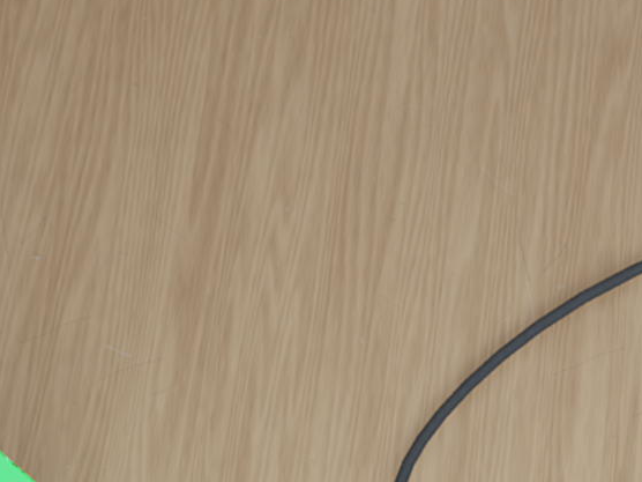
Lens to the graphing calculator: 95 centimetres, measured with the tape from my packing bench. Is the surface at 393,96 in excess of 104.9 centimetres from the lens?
yes
